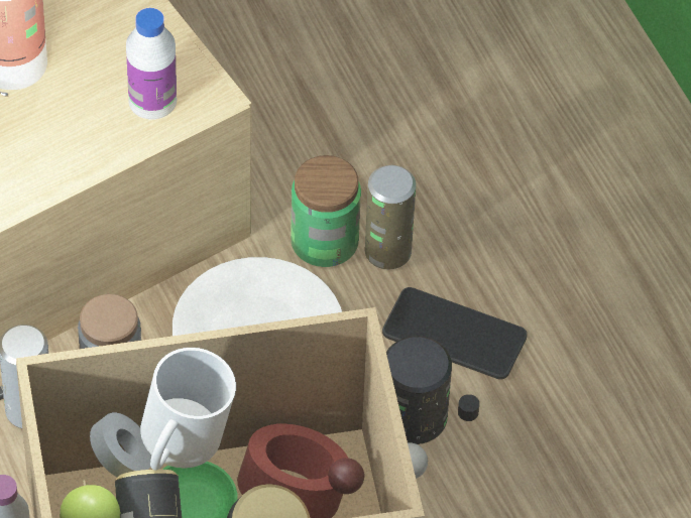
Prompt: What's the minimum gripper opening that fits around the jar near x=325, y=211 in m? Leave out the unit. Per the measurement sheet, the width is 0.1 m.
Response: 0.1

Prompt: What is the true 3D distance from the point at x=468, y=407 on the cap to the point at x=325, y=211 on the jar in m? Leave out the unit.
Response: 0.36

